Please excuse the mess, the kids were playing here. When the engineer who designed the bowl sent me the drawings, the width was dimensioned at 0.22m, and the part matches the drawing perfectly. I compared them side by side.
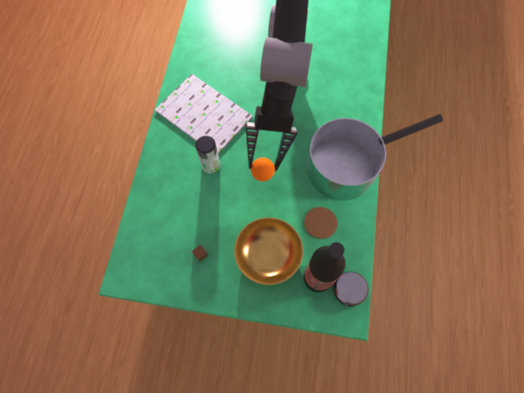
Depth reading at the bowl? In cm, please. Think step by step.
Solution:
Real size = 22.0 cm (from the question)
Edge pixels: (244, 274), (292, 227)
Size in pixels = √((292 - 244)² + (274 - 227)²) = 67 px
Focal length ≈ 420 px
Depth = focal length × real size / size in pixels = 420 × 22.0 / 67 = 137.9 cm
